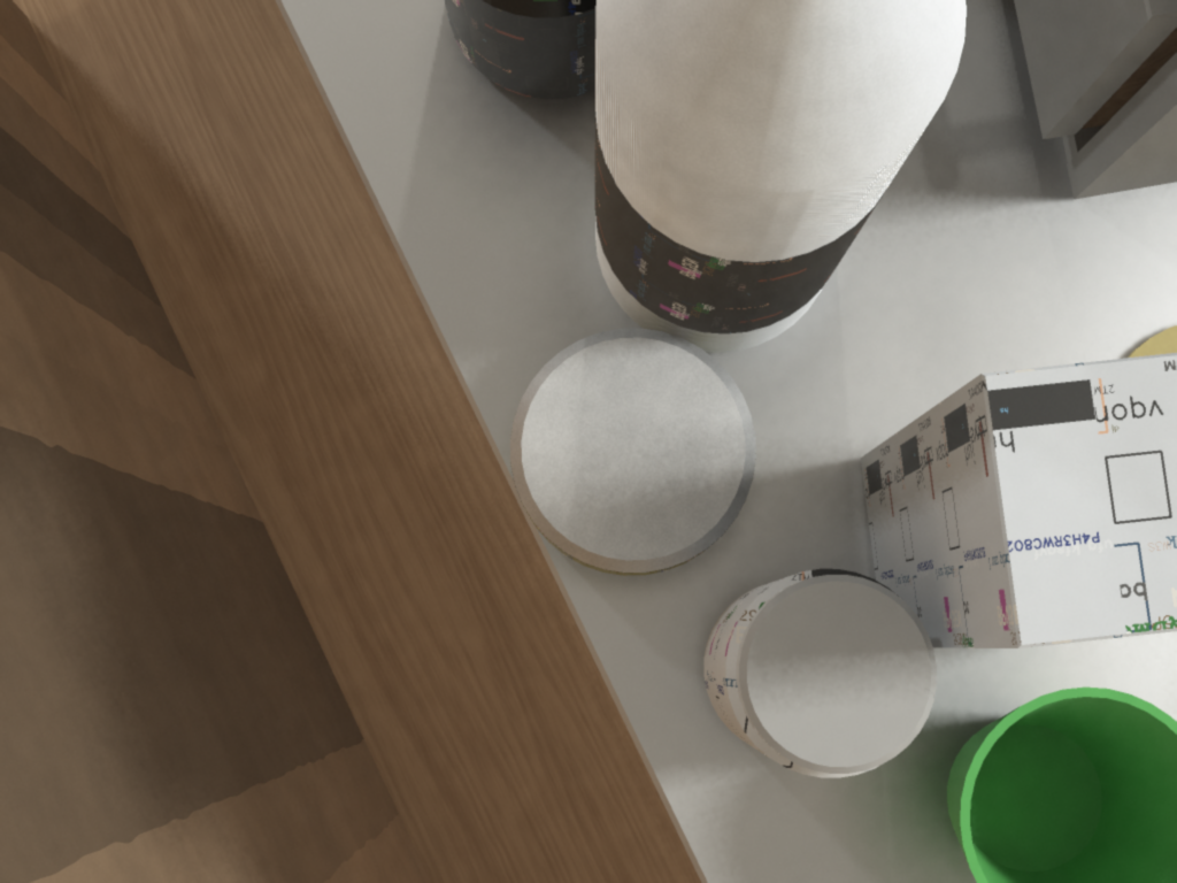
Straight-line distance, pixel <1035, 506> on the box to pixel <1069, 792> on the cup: 0.225 meters.
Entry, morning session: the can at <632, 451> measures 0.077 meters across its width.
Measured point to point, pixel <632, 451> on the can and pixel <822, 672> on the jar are 0.121 meters apart.
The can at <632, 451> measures 0.077 meters across.
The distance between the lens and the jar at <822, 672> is 0.457 meters.
